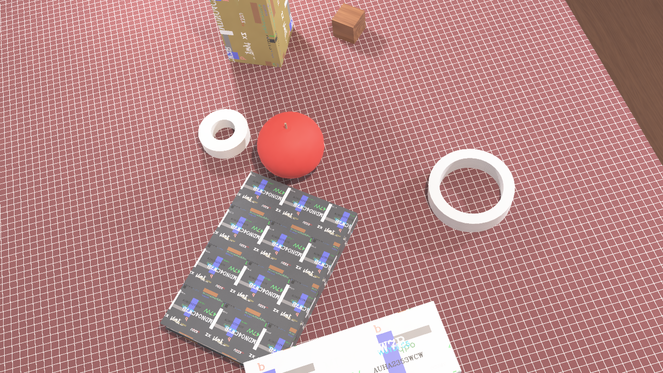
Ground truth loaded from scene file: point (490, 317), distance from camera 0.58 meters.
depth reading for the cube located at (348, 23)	0.71 meters
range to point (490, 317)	0.58 meters
